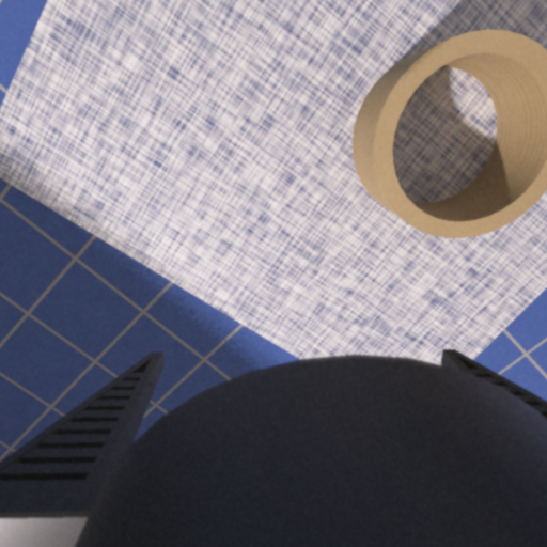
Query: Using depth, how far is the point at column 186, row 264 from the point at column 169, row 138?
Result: Close to 0.078 metres.
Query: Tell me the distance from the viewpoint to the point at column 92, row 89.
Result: Depth: 0.215 metres.
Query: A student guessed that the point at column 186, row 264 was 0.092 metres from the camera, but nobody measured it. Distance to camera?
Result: The point at column 186, row 264 sits about 0.254 metres away.
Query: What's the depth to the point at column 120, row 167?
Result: 0.23 metres from the camera.
